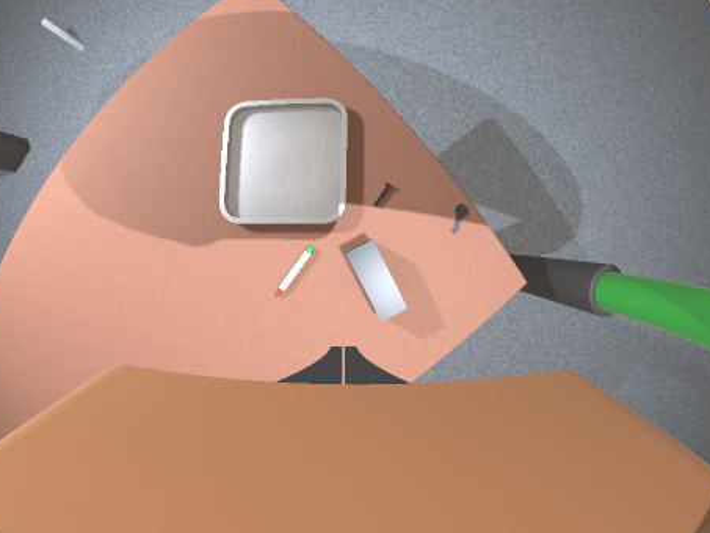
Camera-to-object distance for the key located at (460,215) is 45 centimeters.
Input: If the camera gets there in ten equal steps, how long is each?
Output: 4.5 centimeters.
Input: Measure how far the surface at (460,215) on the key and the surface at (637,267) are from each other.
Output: 157 centimeters.
